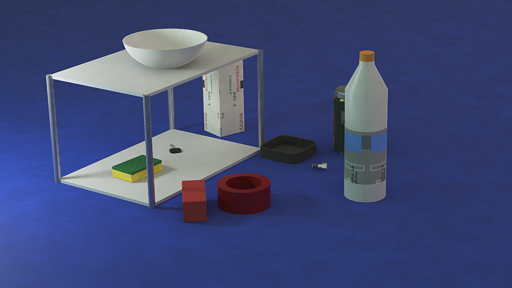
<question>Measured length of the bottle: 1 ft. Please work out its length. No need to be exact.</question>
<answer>1 ft</answer>
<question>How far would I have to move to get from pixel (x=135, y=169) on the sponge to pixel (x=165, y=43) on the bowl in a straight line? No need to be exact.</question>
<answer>around 1 ft</answer>
